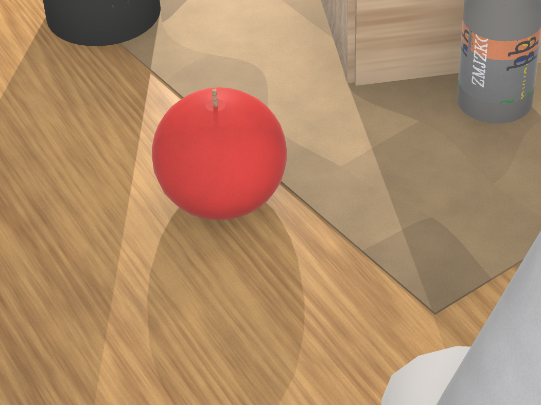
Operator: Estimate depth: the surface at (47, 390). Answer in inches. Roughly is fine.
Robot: 26
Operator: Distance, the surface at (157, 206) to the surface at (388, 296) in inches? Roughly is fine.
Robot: 6
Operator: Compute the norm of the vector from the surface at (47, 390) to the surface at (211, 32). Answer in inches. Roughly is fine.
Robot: 12
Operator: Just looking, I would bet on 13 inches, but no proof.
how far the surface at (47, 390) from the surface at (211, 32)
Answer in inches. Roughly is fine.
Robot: 12
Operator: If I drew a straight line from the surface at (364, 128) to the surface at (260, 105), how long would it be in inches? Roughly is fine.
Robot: 4
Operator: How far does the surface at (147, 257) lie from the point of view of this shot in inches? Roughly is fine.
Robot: 29
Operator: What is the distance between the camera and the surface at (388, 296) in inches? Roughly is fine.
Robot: 28
